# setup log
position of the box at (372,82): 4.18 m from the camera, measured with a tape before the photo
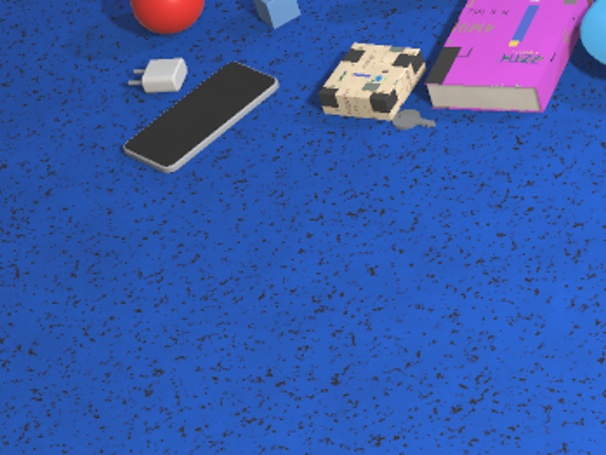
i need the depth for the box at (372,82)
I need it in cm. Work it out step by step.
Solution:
Distance = 418.0 cm (as stated)
No estimate is needed, so the answer is 418.0 cm.
